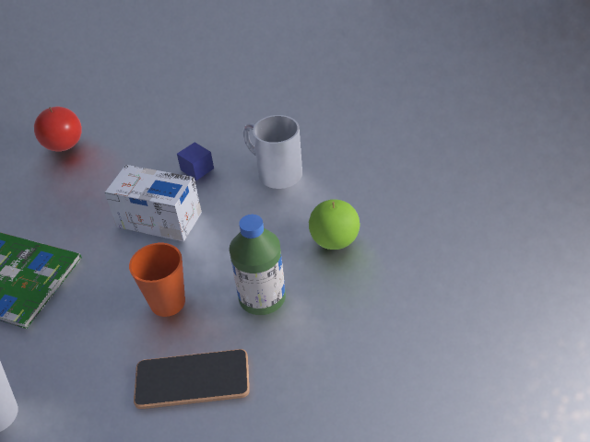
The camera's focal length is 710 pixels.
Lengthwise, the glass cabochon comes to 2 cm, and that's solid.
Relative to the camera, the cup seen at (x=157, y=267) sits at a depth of 99 cm.
